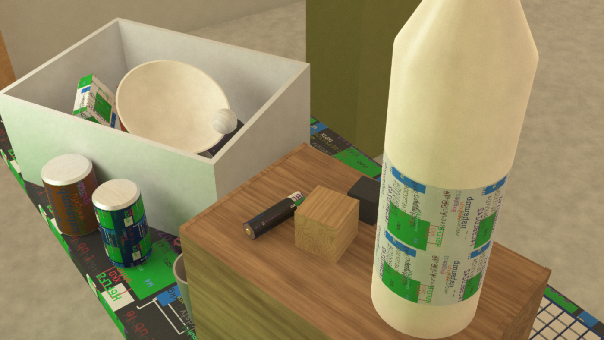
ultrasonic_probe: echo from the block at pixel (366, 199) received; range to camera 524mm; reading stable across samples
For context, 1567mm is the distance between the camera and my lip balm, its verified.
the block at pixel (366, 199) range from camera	524mm
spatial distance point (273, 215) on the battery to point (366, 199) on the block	76mm
